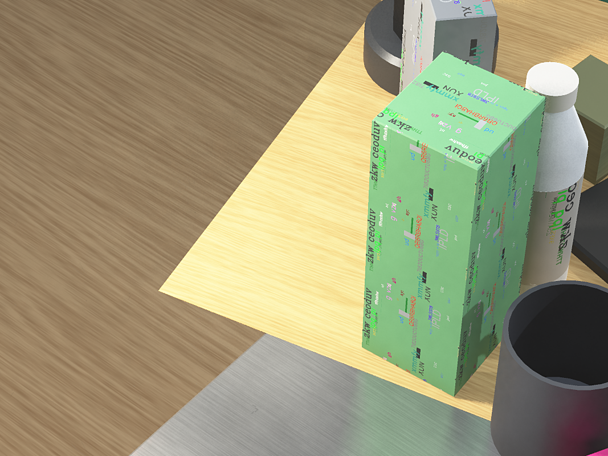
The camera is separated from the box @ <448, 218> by 97.7 centimetres.
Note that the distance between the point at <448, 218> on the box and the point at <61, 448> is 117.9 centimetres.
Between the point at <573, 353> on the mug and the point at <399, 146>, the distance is 18.8 centimetres.
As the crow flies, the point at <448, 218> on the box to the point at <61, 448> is 117.9 centimetres.
